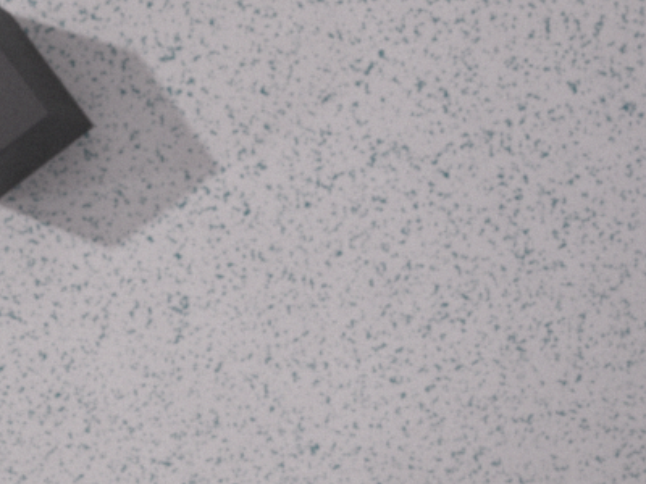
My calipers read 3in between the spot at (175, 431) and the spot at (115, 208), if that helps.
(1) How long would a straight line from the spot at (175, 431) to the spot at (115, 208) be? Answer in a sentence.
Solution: Between the spot at (175, 431) and the spot at (115, 208), the distance is 3in.
